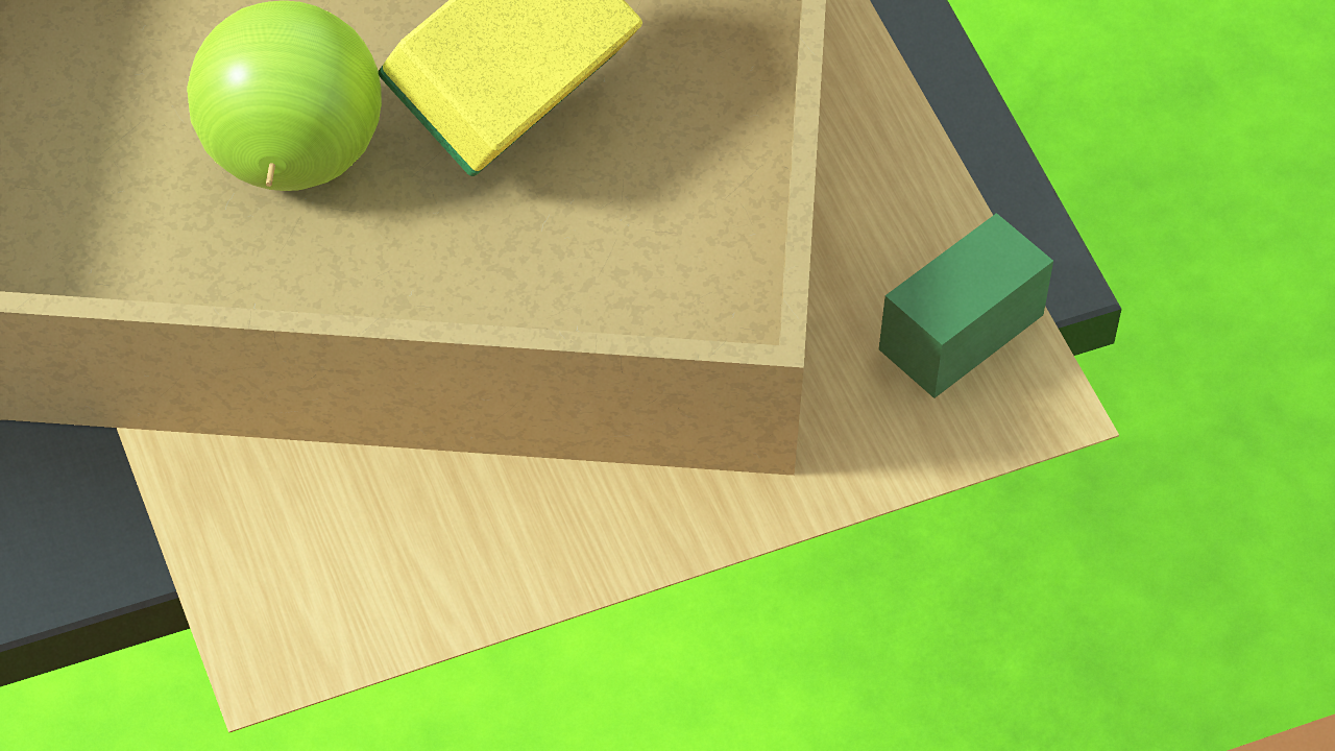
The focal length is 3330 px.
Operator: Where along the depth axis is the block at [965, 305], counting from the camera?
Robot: 4.4 feet
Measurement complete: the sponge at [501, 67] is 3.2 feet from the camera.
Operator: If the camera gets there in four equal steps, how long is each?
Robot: 0.8 feet
